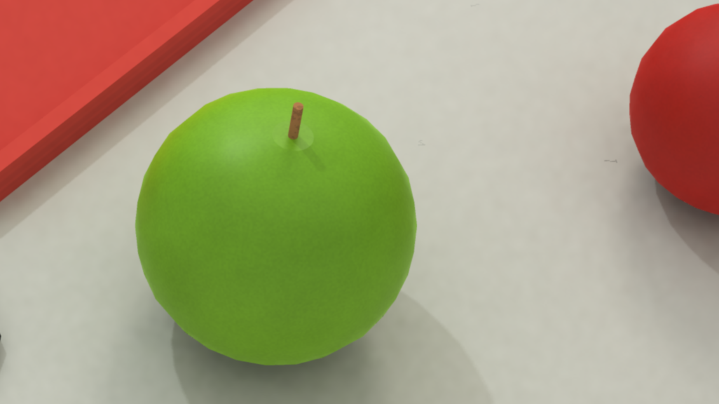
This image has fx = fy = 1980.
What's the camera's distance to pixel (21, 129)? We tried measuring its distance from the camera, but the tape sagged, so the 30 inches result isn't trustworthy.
21.8 inches
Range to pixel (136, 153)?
22 inches
